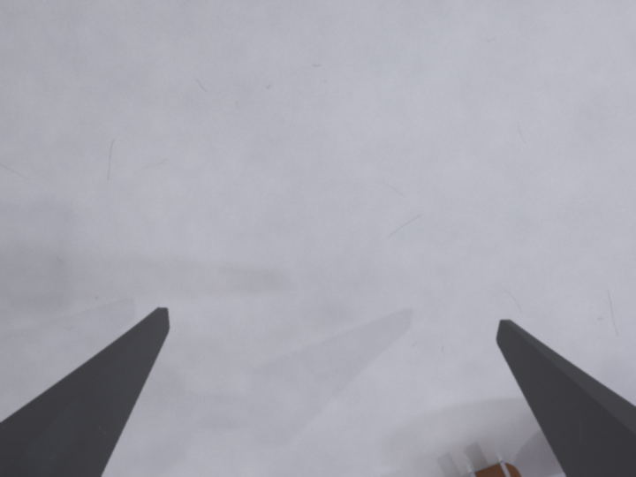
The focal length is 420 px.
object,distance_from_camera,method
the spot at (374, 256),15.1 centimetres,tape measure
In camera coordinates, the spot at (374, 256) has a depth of 15.1 centimetres.
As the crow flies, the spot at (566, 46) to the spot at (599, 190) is 4.9 centimetres.
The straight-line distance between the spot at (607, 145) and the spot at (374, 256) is 8.5 centimetres.
